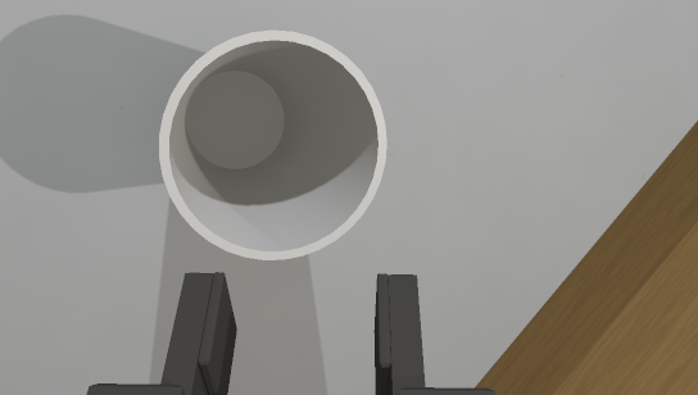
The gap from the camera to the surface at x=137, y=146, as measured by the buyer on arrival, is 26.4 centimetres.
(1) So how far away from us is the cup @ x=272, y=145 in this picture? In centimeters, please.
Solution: 27.6 centimetres
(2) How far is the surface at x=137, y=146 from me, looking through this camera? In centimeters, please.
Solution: 26.4 centimetres
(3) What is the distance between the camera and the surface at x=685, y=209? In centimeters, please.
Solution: 68.4 centimetres
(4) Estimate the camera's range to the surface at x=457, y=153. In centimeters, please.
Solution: 30.4 centimetres
